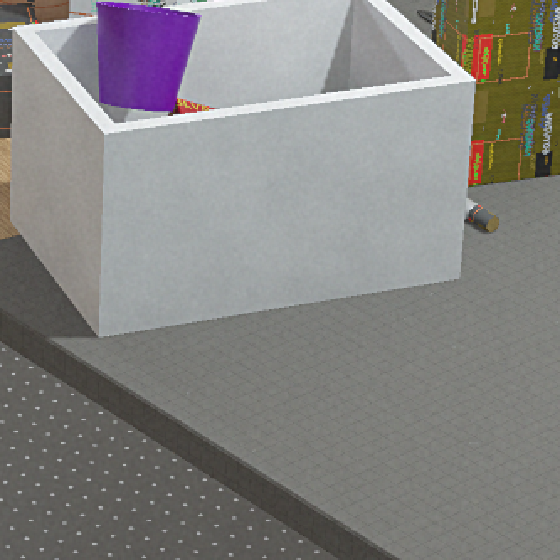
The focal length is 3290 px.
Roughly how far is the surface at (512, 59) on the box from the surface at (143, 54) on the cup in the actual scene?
~0.34 metres
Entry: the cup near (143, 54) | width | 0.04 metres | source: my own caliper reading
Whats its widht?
0.04 metres wide.
